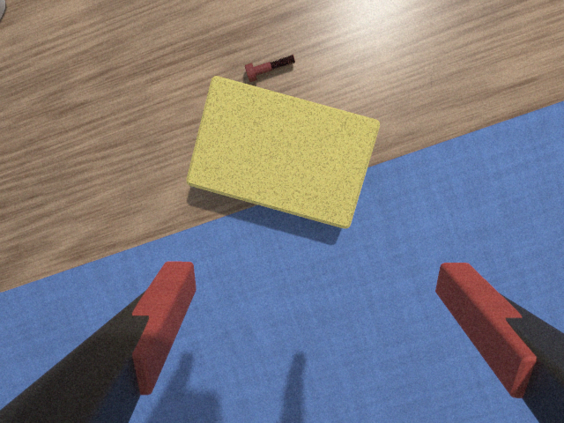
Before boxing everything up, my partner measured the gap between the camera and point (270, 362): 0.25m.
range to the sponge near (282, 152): 0.212m.
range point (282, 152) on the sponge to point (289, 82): 0.057m.
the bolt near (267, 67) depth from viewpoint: 0.224m.
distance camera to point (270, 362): 0.25m.
